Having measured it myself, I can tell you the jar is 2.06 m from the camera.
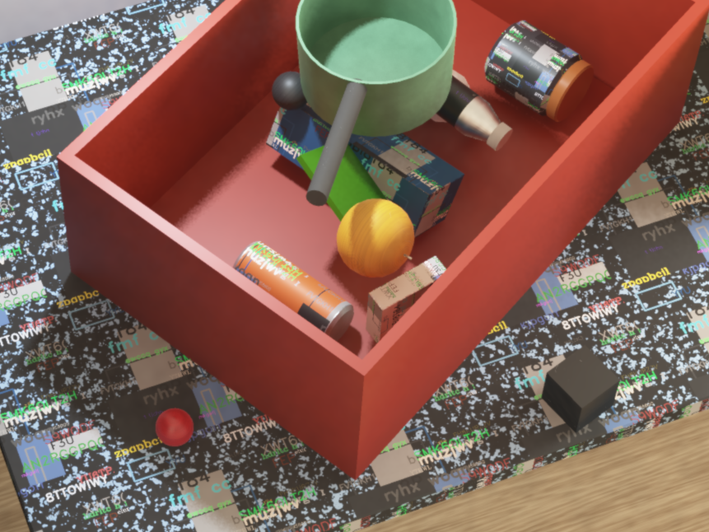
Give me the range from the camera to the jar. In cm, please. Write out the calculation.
Depth = 206.0 cm (from the question)
There's nothing to calculate: the depth is 206.0 cm.
